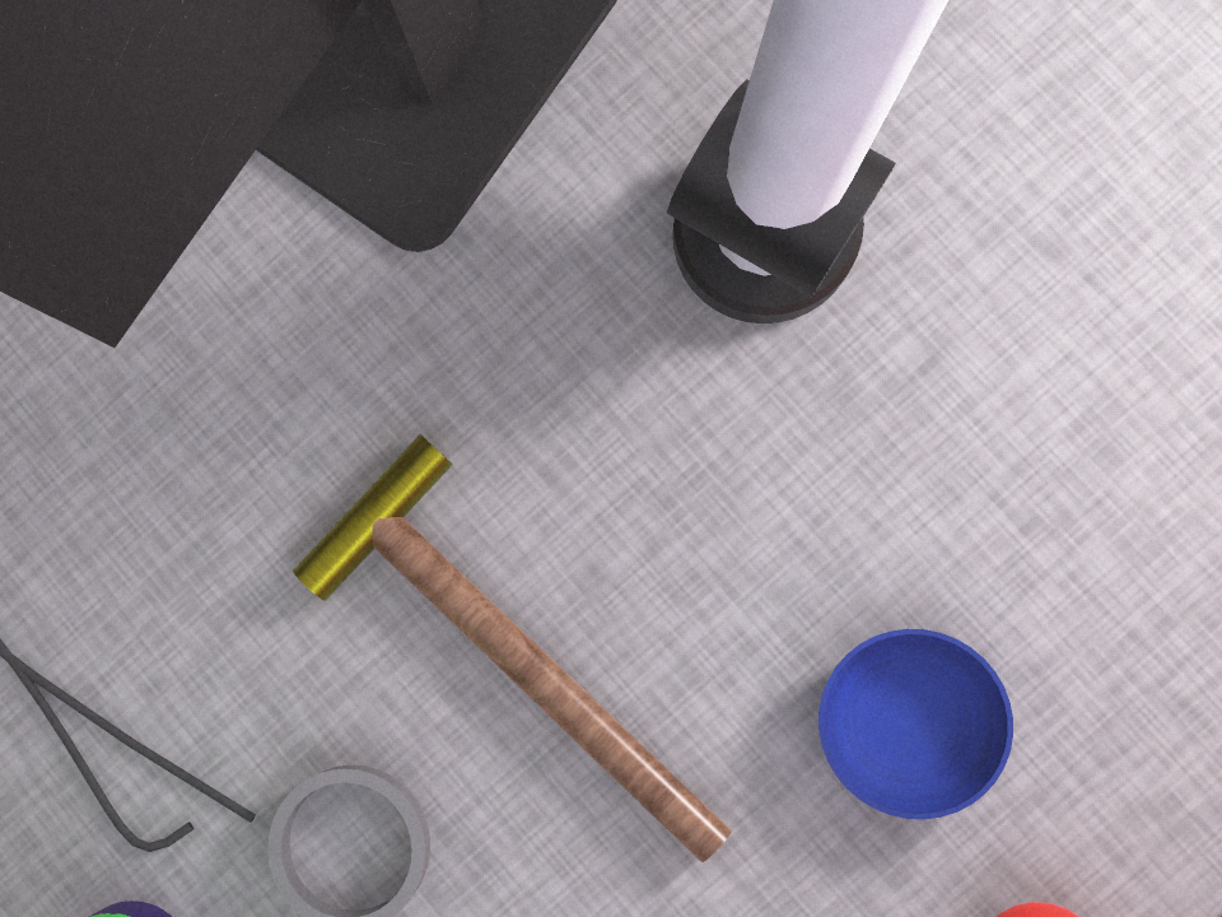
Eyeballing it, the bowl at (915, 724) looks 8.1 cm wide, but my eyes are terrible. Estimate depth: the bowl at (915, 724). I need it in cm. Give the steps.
Physical span ≈ 10.2 cm
Edges: (819, 724), (1012, 724)
Apparent span = 1012 - 819 = 193 px
Focal length ≈ 1610 px
Distance from the camera = focal length · physical span / apparent span = 1610 · 10.2 / 193 = 85.1 cm
